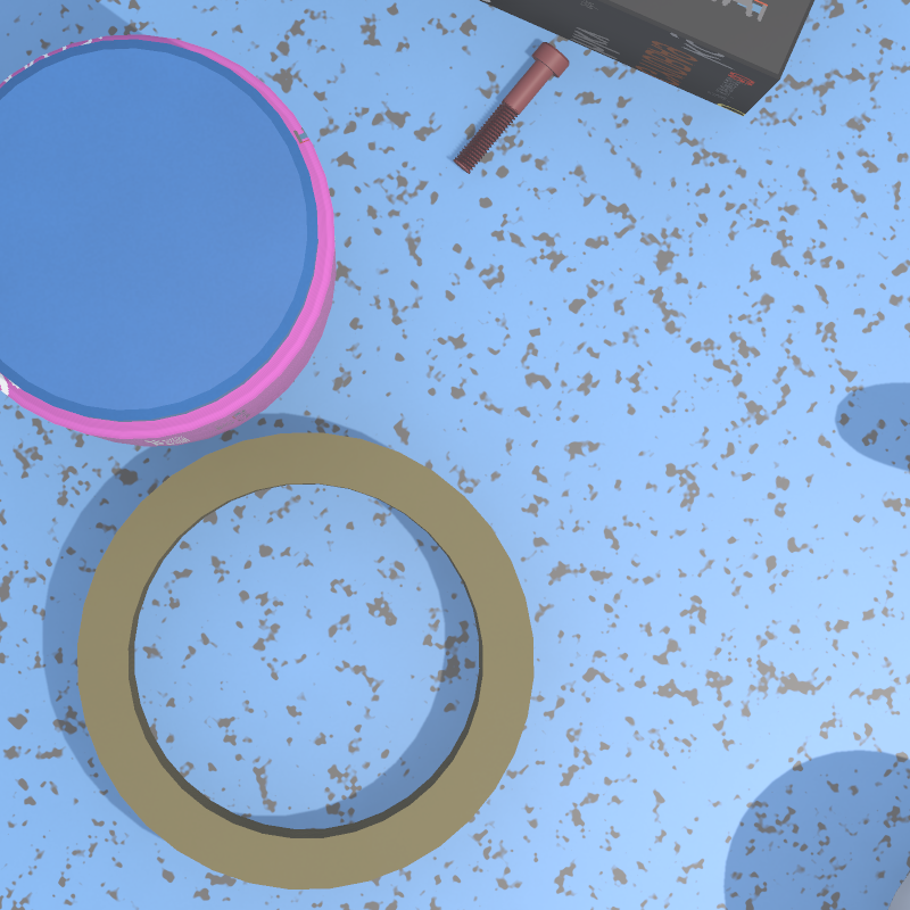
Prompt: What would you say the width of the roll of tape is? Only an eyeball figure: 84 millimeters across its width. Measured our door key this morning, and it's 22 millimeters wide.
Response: 97 millimeters

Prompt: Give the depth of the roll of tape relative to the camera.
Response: 812 millimeters

